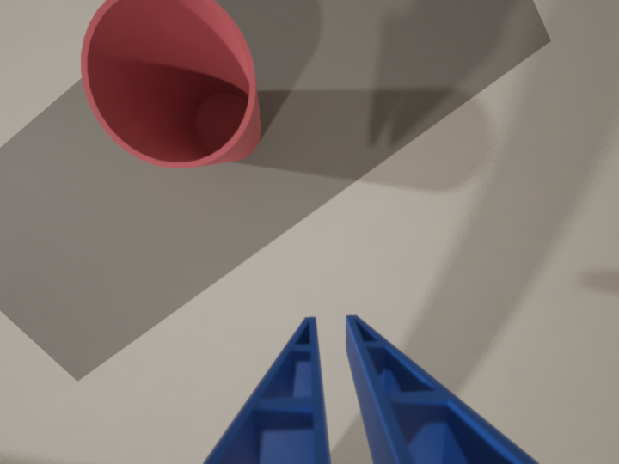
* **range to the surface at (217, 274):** 237 mm
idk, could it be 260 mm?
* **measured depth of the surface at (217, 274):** 237 mm
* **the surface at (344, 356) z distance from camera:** 259 mm
